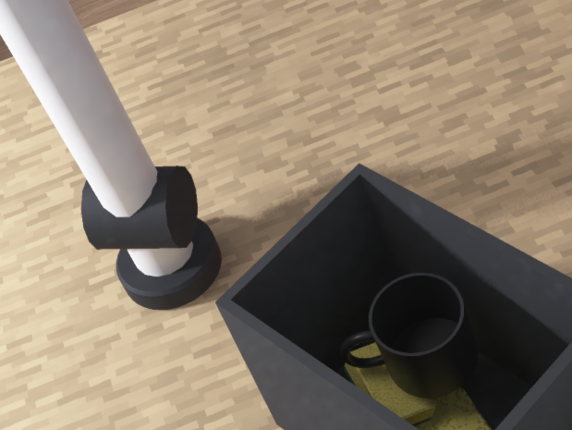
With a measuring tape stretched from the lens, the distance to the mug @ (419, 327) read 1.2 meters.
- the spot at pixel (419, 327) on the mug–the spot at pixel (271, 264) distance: 0.174 meters
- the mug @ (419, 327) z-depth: 1.2 meters
